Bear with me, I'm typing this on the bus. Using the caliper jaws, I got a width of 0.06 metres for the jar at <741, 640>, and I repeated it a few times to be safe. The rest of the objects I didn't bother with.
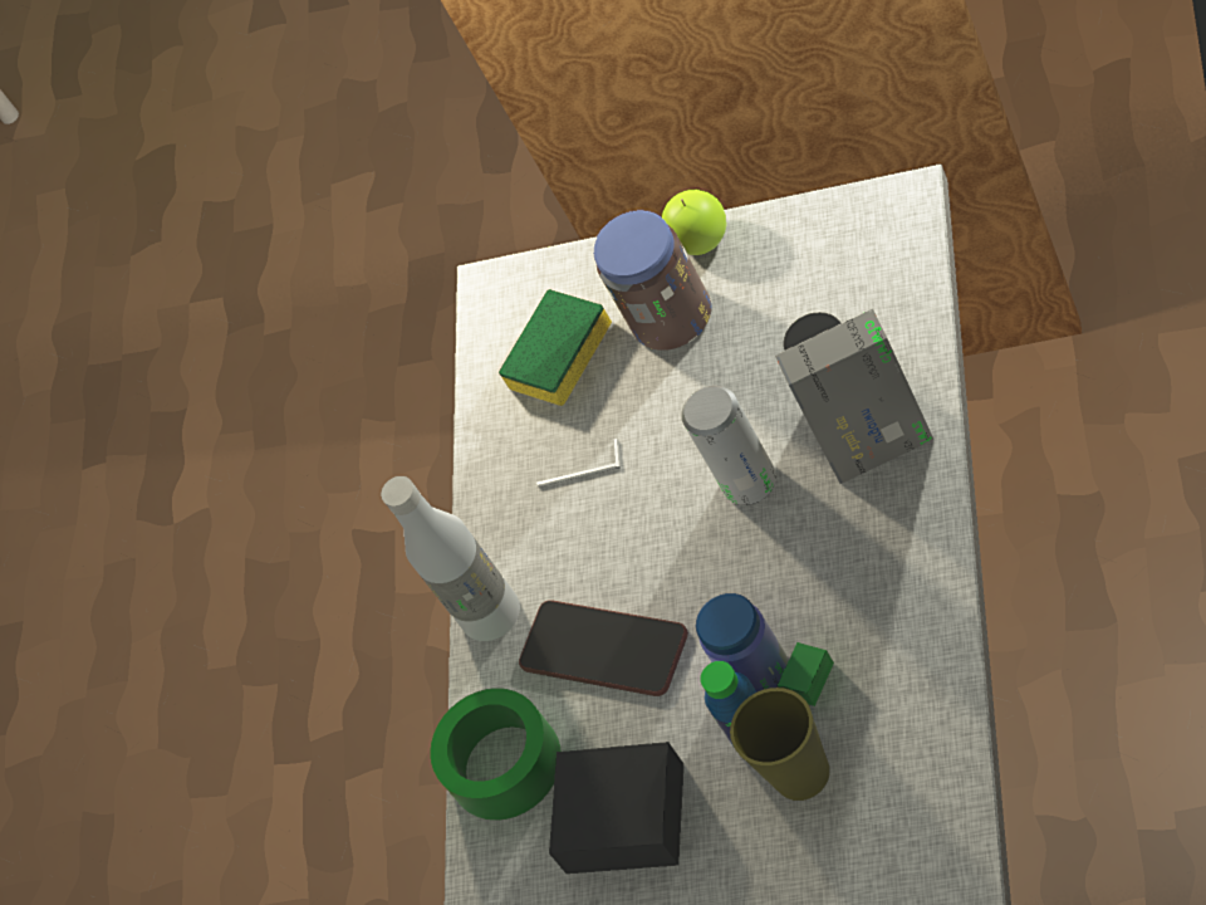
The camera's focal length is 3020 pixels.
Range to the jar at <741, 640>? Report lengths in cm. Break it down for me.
Actual size ≈ 6.0 cm (your figure)
Edges: (714, 661), (769, 628)
Apparent size = √((769 - 714)² + (661 - 628)²) = 64 px
Depth = focal length · actual size / apparent size = 3020 · 6.0 / 64 = 283.1 cm
